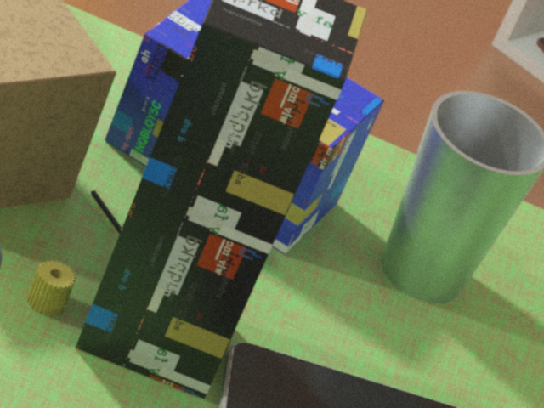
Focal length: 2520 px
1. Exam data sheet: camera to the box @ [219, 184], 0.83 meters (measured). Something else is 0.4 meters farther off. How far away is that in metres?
1.23
